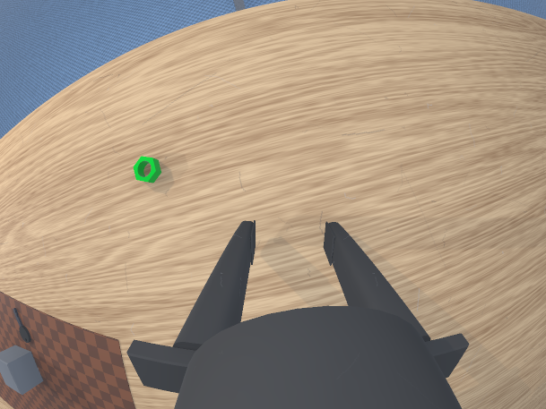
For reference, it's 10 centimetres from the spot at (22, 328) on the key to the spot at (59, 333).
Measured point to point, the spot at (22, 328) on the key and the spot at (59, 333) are 10 centimetres apart.
